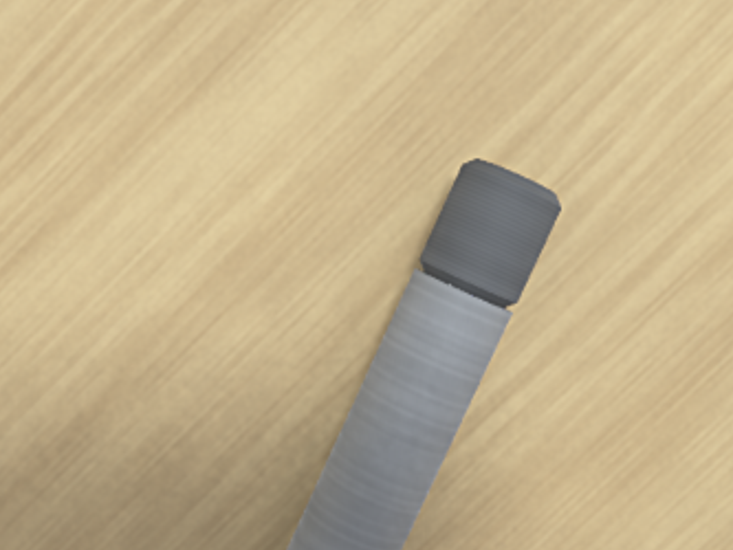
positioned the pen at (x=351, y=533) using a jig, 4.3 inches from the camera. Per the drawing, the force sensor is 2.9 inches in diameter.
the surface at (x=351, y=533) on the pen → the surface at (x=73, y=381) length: 1.3 inches
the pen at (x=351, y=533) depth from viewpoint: 4.3 inches
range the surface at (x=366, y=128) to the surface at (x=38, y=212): 1.3 inches
